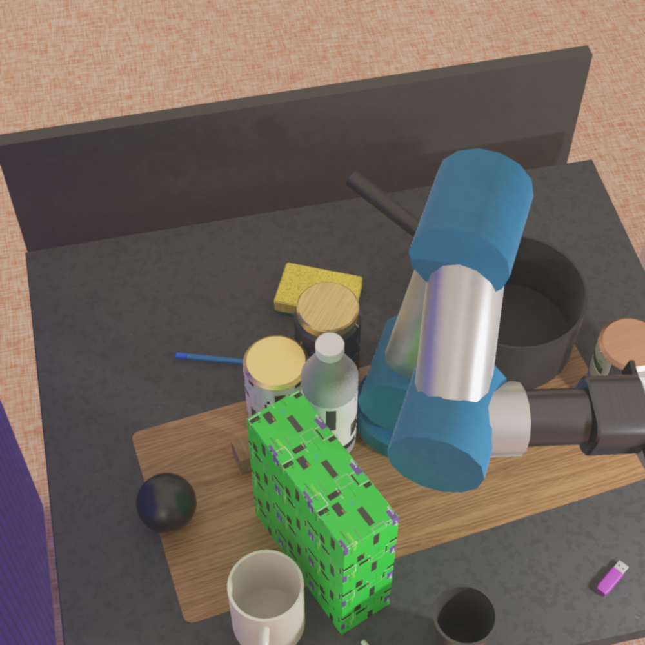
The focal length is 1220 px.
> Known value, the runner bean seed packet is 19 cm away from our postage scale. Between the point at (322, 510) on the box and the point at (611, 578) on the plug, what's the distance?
The 3D distance between the point at (322, 510) on the box and the point at (611, 578) on the plug comes to 37.2 cm.
